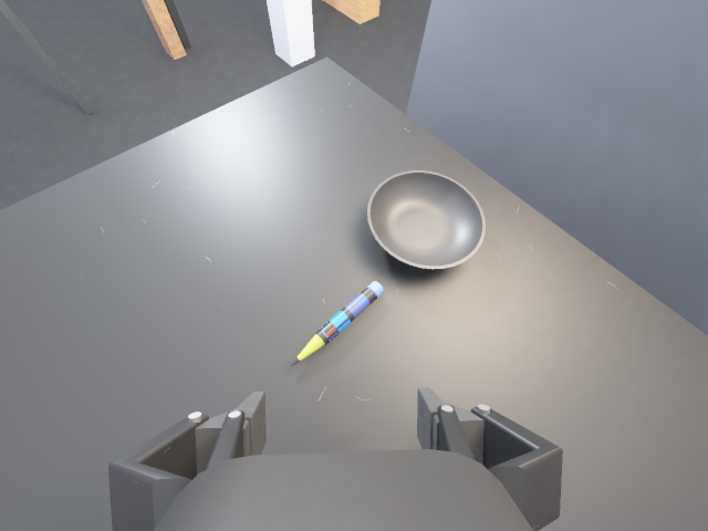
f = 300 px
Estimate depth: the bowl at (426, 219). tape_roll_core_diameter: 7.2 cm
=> about 32.5 cm
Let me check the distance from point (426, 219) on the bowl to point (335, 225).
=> about 9.8 cm
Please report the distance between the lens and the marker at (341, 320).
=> about 26.2 cm
